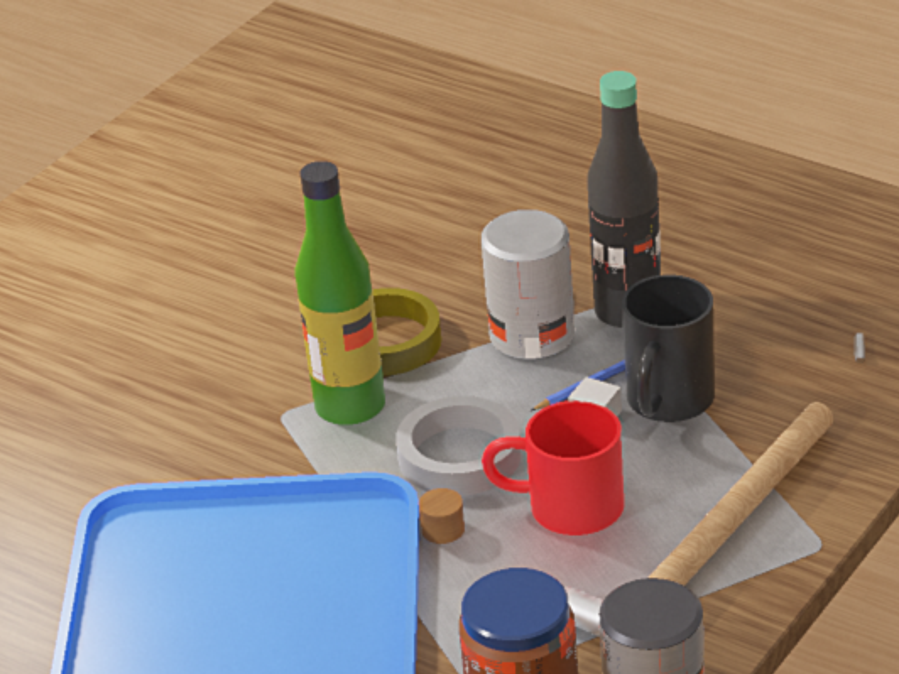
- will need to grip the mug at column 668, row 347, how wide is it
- Roughly 0.07 m.
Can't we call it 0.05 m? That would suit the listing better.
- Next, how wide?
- Roughly 0.07 m.
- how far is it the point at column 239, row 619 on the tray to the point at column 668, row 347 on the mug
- Roughly 0.41 m.
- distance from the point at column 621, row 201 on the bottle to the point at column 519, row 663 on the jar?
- Roughly 0.53 m.
